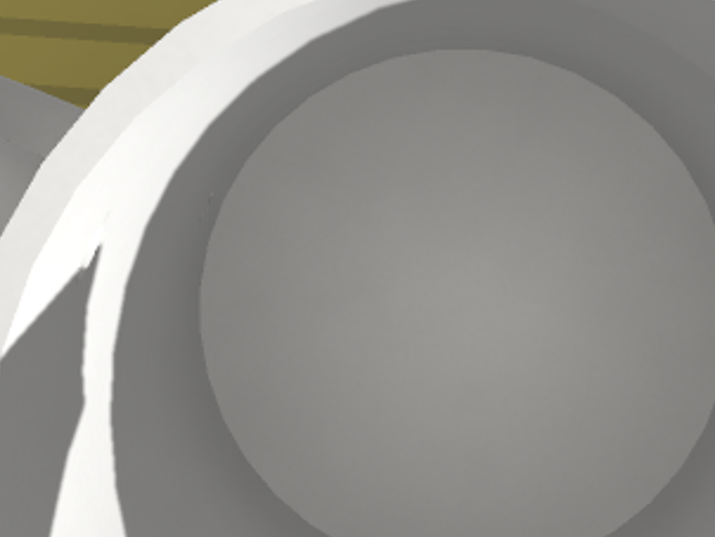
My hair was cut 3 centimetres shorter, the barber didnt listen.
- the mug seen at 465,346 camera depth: 21 centimetres
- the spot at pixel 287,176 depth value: 21 centimetres
